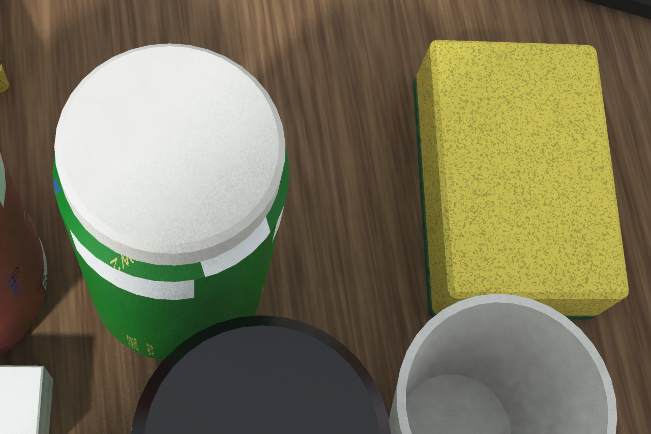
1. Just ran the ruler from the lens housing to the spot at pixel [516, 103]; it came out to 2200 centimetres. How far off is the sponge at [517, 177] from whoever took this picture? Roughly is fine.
40 centimetres
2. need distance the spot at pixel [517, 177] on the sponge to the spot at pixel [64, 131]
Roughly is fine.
19 centimetres
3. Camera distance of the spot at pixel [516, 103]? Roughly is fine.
About 41 centimetres, going by the photo. Is 2200 centimetres a typo?
